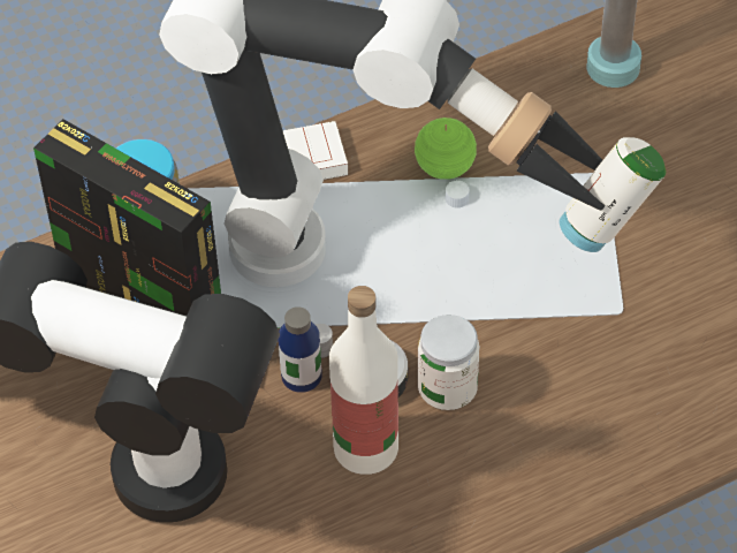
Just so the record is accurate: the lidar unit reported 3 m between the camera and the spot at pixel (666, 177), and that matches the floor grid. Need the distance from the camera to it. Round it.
3 m
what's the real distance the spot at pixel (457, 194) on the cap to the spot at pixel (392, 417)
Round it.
around 0.4 m
